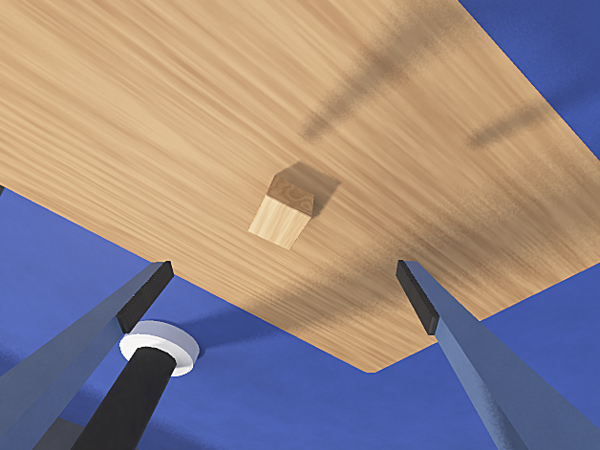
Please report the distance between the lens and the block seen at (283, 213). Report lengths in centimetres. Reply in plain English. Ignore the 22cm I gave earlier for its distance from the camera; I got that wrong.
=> 16.3cm from the camera.
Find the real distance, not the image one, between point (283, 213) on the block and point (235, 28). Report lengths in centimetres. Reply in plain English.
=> That's roughly 10.5cm.
